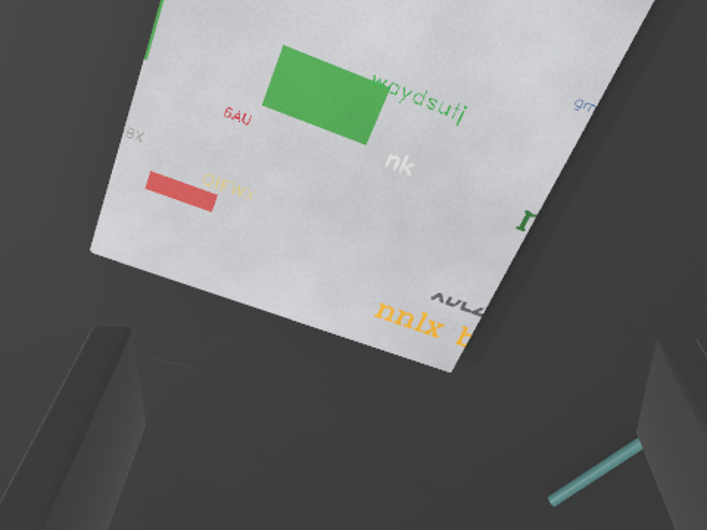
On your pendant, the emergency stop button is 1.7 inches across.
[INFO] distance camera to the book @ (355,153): 10.1 inches
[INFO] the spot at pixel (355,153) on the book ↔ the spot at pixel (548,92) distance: 2.4 inches
